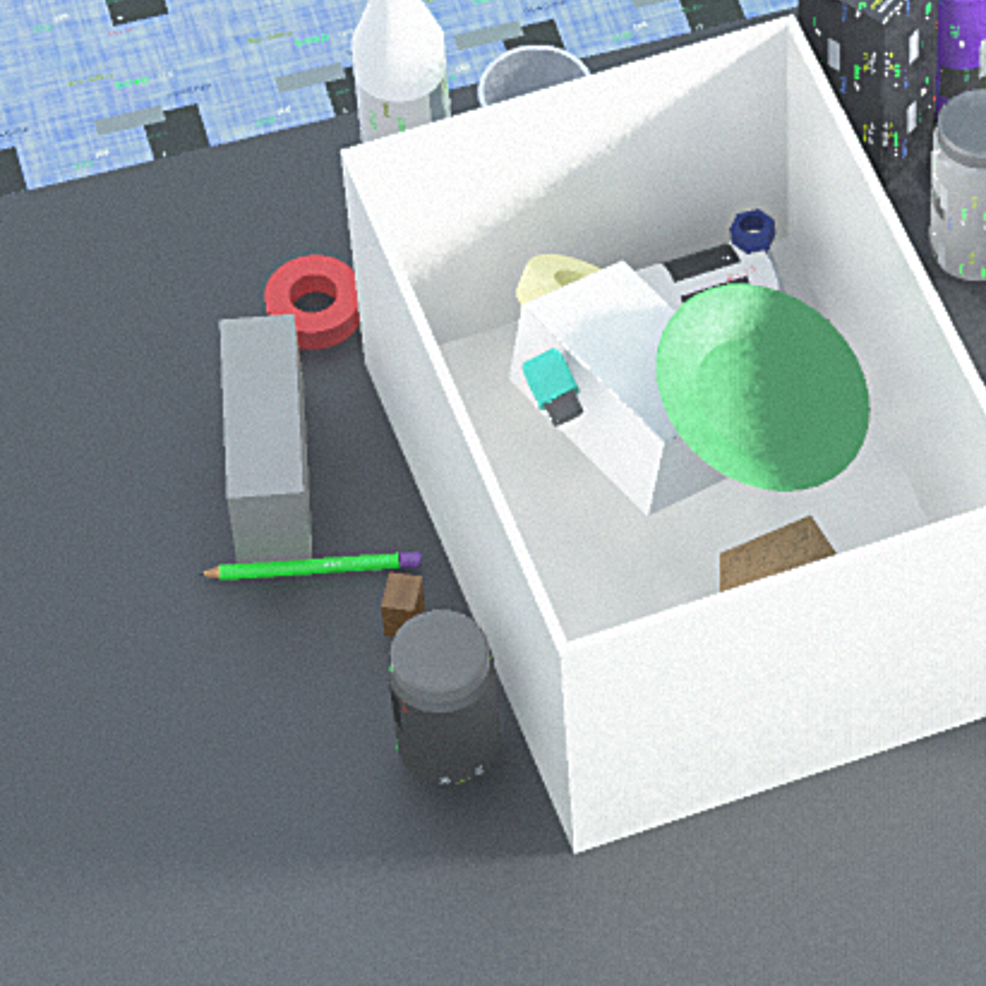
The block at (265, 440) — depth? It's about 3.24 m away.
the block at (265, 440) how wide Around 0.05 m, I'd say.
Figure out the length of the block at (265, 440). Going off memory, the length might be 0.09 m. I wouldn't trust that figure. Around 0.16 m, longest side.
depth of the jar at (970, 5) Roughly 3.38 m.
